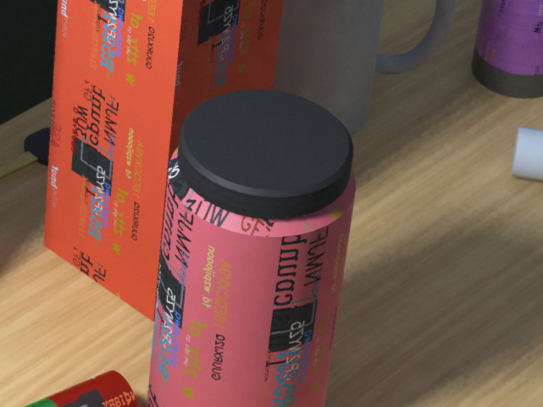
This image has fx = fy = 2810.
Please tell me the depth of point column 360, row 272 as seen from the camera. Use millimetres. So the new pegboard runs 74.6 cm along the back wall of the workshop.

roughly 1322 millimeters

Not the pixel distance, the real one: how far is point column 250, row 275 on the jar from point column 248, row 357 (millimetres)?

roughly 44 millimeters

